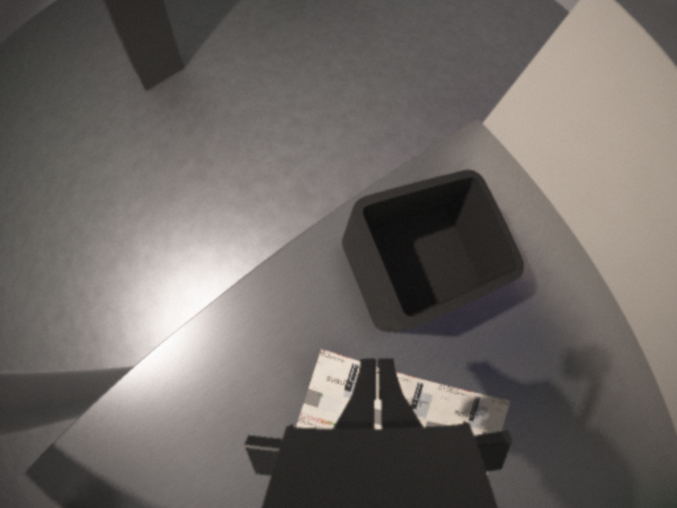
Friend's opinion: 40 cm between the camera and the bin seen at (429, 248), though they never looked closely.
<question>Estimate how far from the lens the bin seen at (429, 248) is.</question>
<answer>32 cm</answer>
